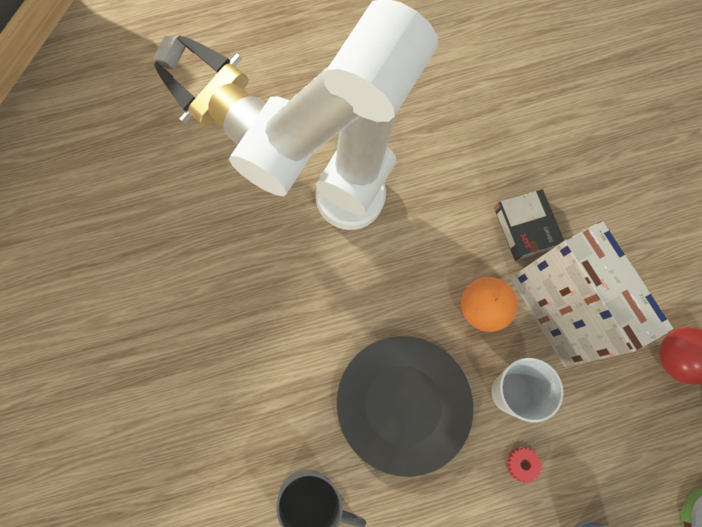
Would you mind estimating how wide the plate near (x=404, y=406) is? ~19.2 centimeters.
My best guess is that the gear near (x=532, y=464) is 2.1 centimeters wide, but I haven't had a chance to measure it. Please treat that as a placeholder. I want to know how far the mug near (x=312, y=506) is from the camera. ~102.5 centimeters.
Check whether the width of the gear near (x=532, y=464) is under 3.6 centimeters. No.
